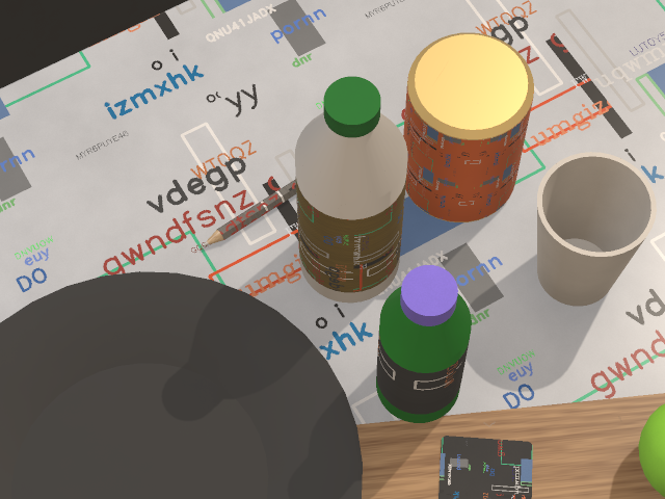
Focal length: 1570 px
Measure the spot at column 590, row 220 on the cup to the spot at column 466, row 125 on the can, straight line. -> 120 mm.
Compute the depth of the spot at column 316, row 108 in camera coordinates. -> 1032 mm.
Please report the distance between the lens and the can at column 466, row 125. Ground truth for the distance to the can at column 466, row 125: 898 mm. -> 898 mm.
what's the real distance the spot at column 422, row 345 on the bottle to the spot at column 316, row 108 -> 245 mm.
